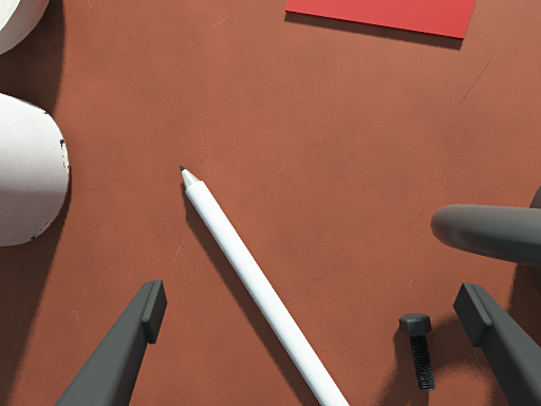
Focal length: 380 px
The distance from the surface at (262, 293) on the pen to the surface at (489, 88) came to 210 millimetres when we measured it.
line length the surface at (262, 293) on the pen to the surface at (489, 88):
210 millimetres
